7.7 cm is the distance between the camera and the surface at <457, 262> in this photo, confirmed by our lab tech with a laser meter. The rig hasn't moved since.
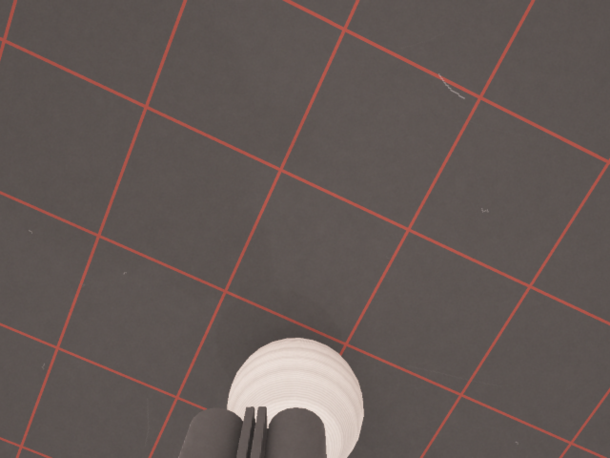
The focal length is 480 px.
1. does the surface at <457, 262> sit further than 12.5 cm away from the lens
No
